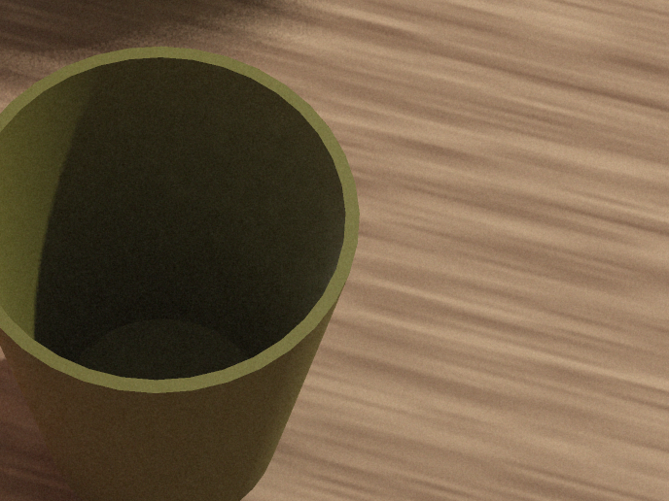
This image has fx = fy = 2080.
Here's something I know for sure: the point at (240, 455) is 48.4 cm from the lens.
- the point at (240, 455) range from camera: 48.4 cm
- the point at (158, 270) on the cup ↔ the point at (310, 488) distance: 6.8 cm
